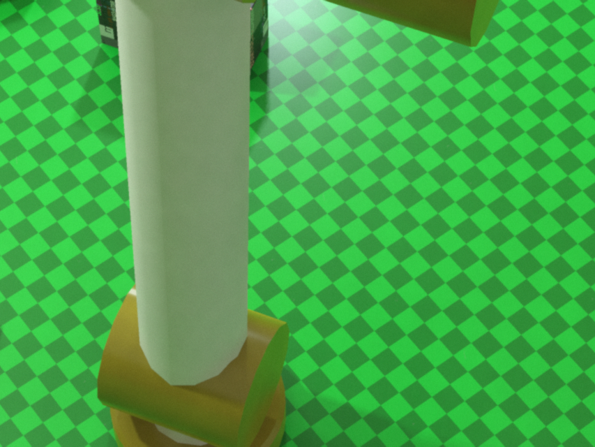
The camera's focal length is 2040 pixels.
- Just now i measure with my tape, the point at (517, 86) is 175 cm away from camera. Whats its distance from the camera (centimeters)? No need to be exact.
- 175 cm
